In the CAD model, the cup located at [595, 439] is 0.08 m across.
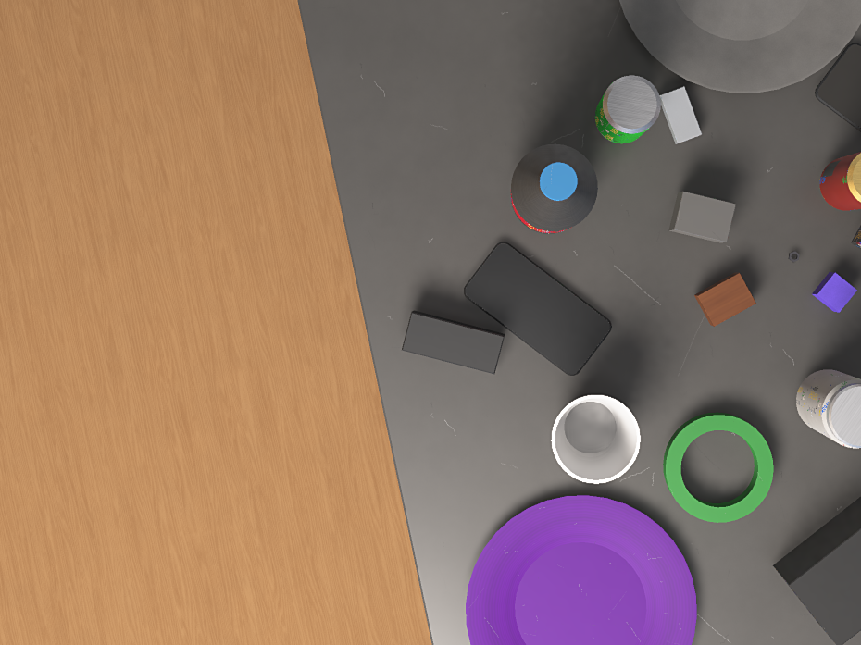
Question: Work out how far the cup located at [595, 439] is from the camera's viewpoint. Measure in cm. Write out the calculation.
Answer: Actual size ~ 8.0 cm (as stated)
Endpoints: (552, 439), (639, 439)
Size in the image = 639 - 552 = 87 px
Focal length ~ 1560 px
Distance = focal length * actual size / size in the image = 1560 * 8.0 / 87 = 143.4 cm
